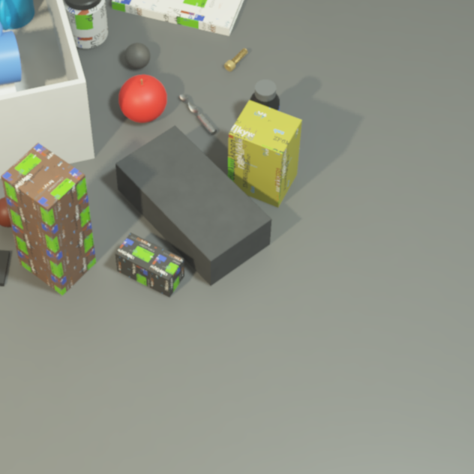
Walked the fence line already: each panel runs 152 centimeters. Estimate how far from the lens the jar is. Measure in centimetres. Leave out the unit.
197
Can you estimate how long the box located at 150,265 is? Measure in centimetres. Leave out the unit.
9
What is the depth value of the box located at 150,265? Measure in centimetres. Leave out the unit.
175
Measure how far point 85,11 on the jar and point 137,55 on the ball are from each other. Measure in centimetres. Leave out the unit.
10
